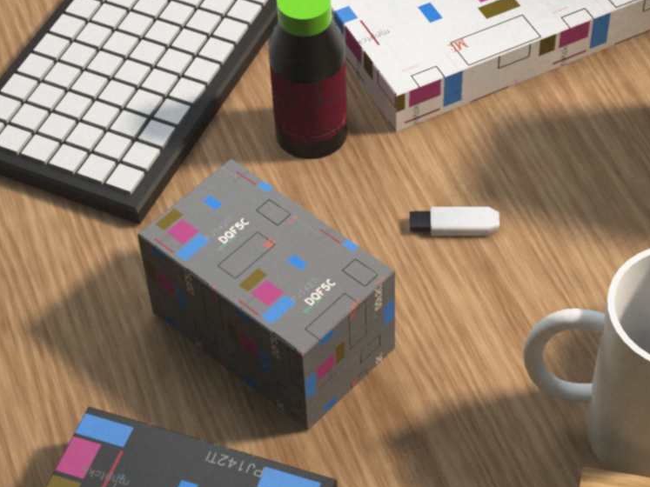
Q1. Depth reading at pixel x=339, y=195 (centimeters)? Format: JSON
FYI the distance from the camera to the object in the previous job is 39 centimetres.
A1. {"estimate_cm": 94.9}

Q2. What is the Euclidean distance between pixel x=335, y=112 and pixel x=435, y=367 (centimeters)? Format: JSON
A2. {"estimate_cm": 17}

